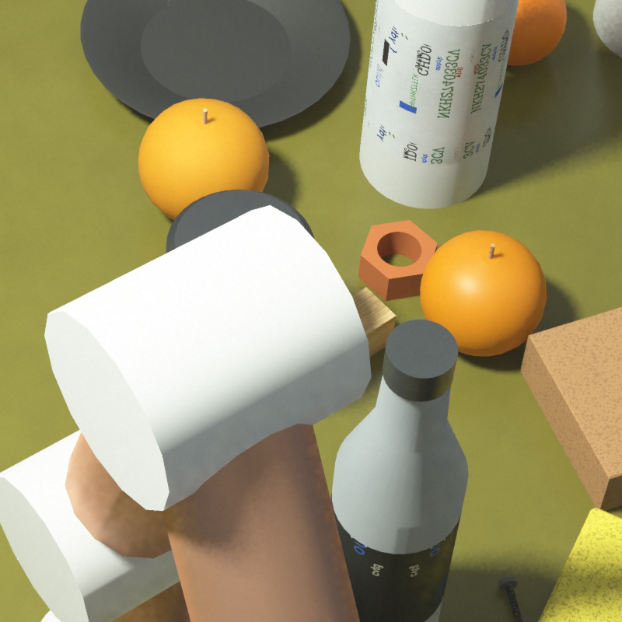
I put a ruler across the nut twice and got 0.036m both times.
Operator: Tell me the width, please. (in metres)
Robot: 0.036m
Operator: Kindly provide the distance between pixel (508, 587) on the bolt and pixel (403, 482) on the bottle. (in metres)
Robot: about 0.173m
